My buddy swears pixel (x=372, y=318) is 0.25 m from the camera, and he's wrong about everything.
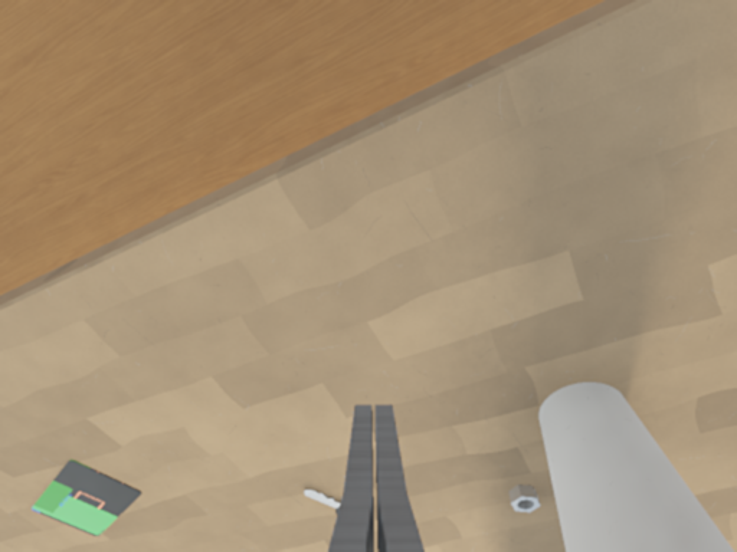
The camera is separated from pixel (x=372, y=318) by 0.22 m.
